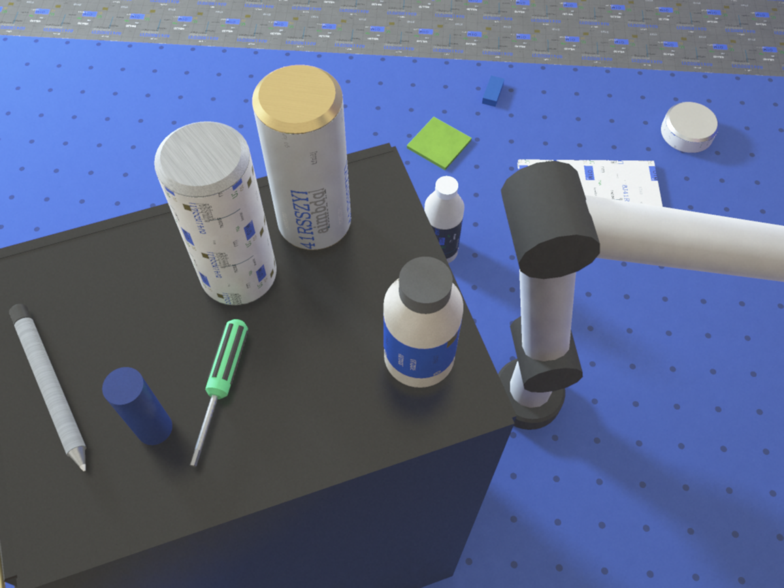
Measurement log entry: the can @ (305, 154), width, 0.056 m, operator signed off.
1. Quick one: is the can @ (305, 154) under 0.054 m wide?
no
